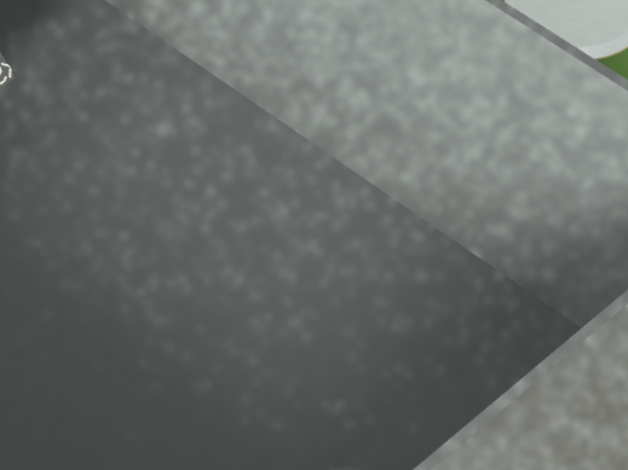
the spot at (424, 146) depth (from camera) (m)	1.55
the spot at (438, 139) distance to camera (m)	1.53
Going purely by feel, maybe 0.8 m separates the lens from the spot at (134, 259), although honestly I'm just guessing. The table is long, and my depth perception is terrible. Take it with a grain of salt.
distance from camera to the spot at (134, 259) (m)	1.57
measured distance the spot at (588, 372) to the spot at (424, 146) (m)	0.24
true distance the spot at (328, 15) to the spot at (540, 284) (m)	0.16
